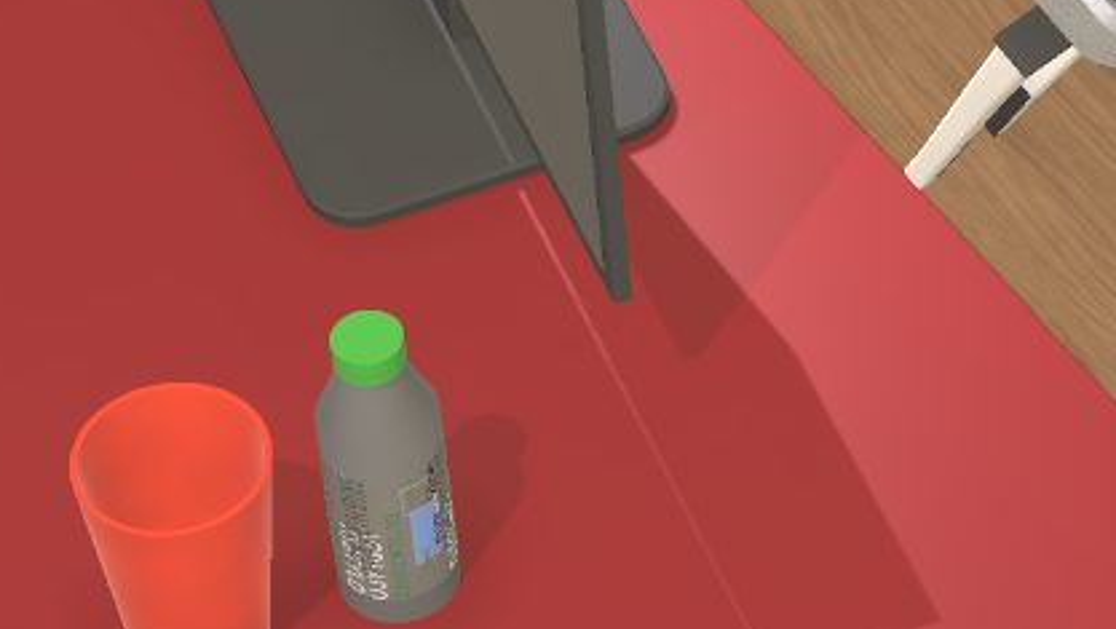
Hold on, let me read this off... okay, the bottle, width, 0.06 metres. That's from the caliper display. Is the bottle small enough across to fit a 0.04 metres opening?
No
